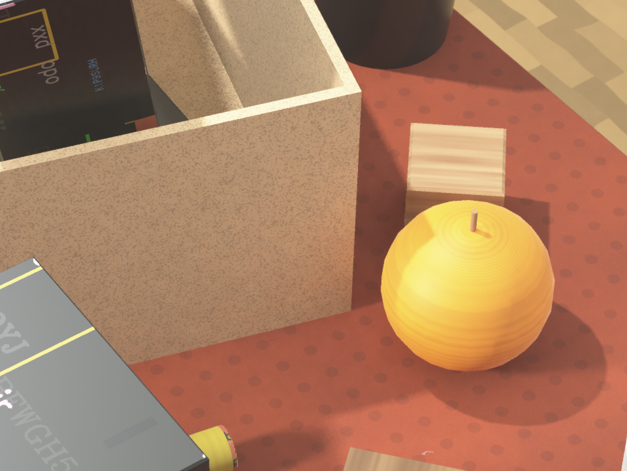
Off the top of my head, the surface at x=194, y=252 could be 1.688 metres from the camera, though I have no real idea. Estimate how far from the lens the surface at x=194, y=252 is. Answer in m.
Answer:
1.009 metres.
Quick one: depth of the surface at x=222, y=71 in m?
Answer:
1.157 metres.
